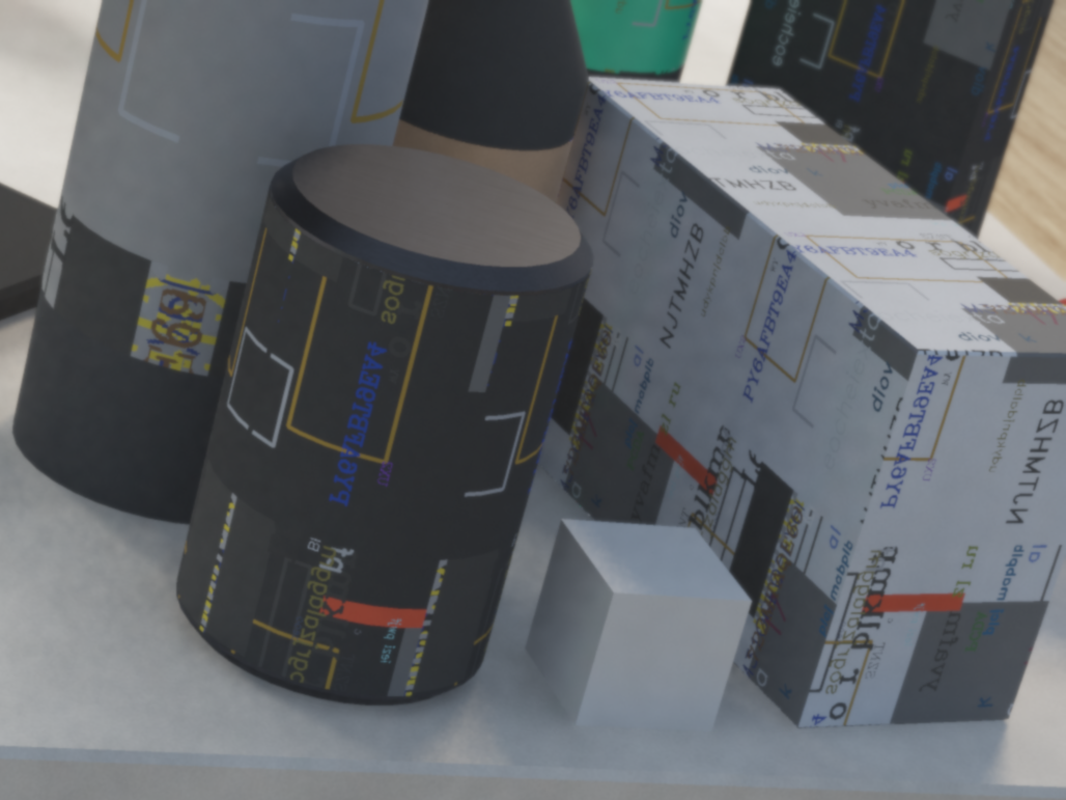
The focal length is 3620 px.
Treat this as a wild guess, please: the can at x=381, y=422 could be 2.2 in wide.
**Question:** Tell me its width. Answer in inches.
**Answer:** 2.9 in

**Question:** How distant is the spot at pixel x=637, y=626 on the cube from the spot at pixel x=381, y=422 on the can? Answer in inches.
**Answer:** 3.4 in

